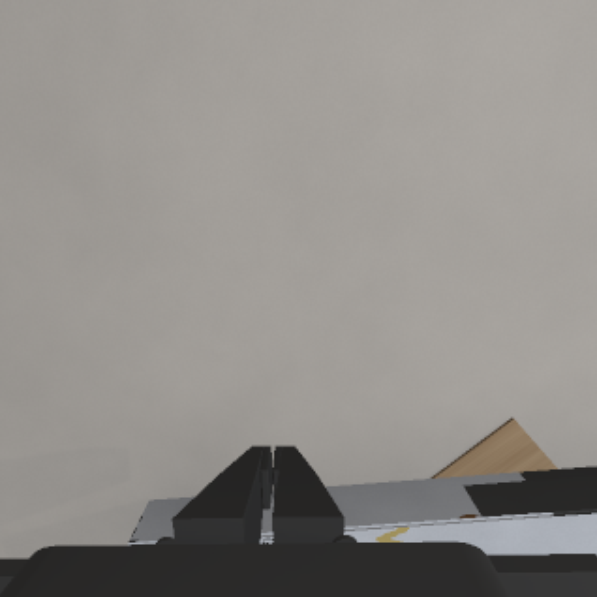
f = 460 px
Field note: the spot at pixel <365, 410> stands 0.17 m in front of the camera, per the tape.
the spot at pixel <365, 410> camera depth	0.17 m
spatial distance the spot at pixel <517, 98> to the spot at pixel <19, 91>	0.15 m
